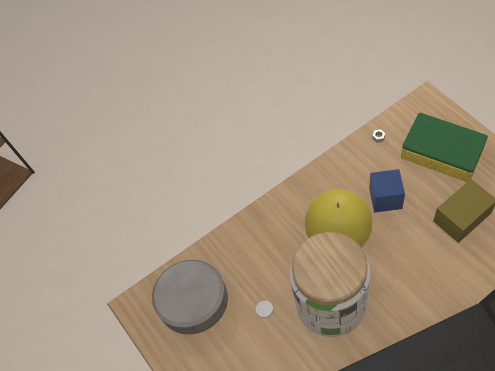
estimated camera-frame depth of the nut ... 81 cm
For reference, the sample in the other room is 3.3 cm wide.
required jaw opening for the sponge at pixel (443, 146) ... 7.1 cm
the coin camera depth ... 68.7 cm
